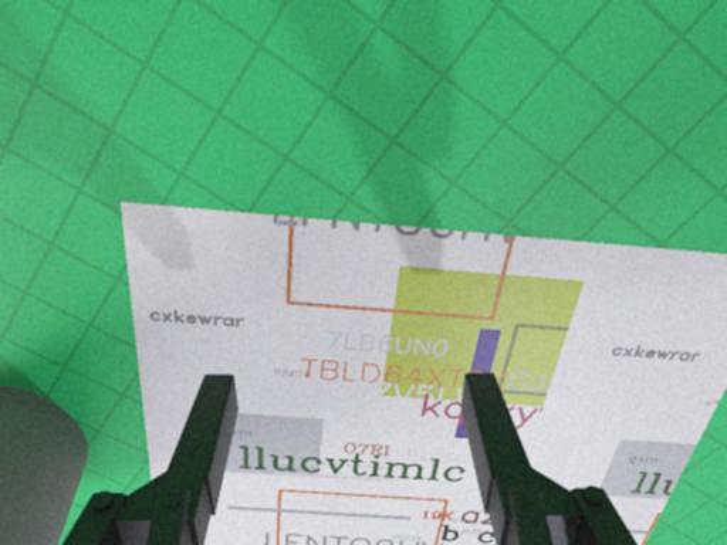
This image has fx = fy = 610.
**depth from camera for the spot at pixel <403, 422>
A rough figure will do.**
approx. 23 centimeters

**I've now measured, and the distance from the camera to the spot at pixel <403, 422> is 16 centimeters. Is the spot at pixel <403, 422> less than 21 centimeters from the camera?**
yes

